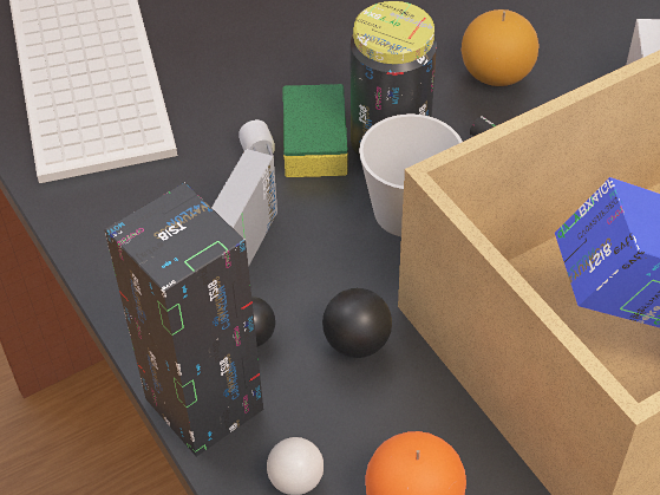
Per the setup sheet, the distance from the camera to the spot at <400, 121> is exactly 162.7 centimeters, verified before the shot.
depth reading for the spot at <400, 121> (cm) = 162.7
